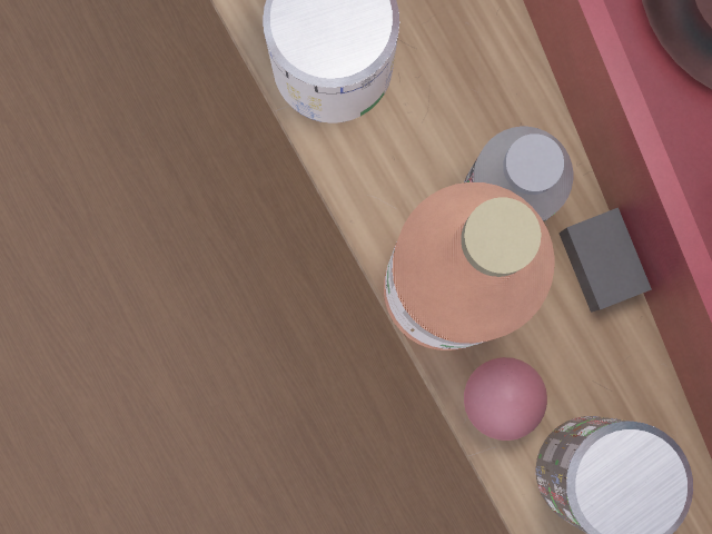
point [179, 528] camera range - 156.6 centimetres
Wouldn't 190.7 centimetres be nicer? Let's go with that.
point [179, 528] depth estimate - 156.6 centimetres
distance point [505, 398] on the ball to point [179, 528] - 86.4 centimetres
